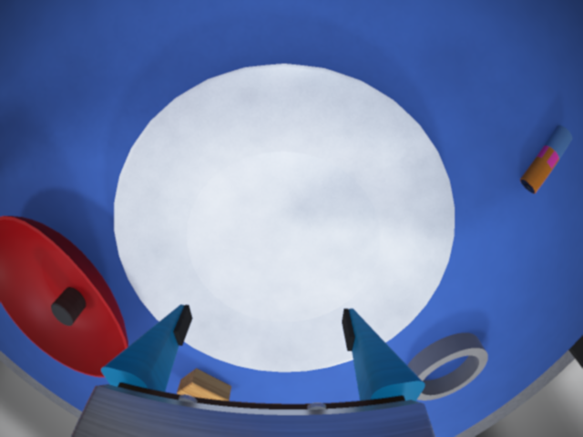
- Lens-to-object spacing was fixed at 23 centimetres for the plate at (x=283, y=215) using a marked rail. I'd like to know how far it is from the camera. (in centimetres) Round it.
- 23 centimetres
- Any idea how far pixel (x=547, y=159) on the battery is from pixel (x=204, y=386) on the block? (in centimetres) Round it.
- 47 centimetres
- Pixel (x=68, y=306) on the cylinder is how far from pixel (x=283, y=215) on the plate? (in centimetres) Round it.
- 27 centimetres
